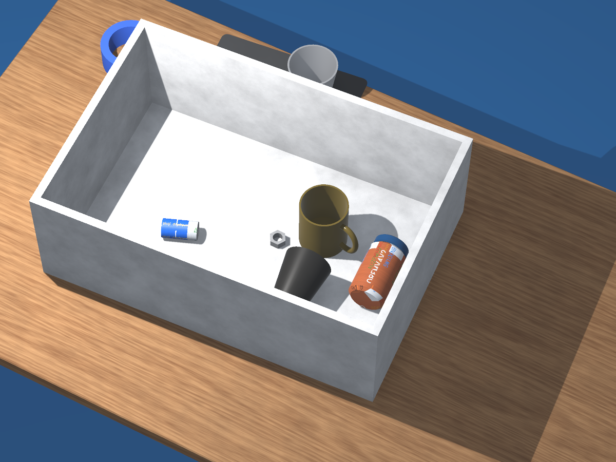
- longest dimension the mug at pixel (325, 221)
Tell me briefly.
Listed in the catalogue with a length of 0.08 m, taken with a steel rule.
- From what you told me, 0.08 m.
